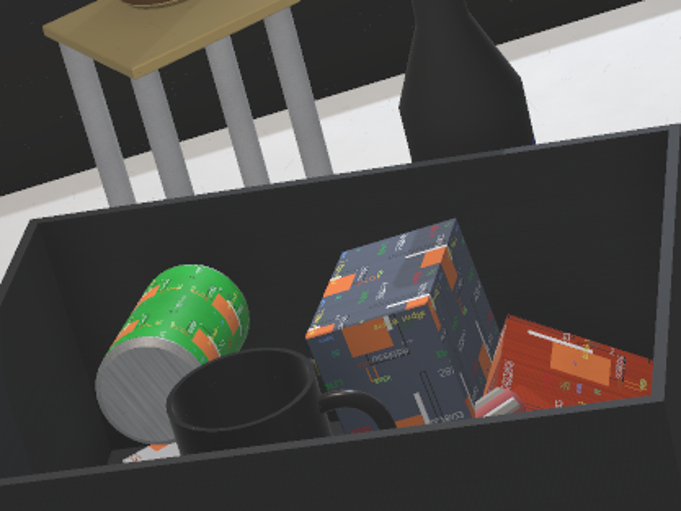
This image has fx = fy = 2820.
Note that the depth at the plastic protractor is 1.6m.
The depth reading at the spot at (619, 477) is 1.4m.
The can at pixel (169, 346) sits 1.6m from the camera.
